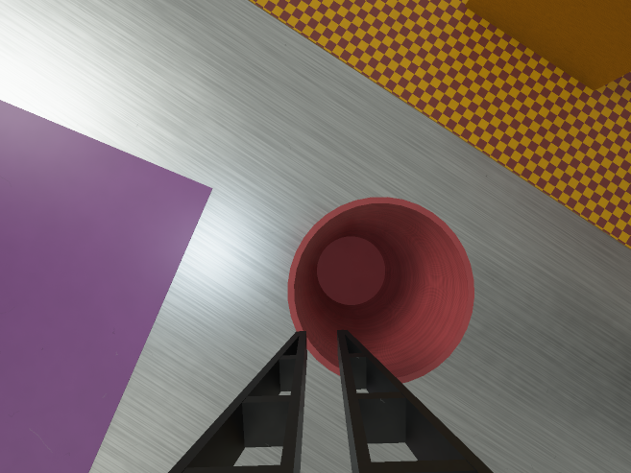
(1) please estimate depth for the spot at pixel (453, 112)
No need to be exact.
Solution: 1.11 m
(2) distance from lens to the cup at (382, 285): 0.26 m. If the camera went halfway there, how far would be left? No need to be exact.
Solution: 0.13 m
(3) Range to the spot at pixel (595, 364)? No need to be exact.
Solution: 0.27 m
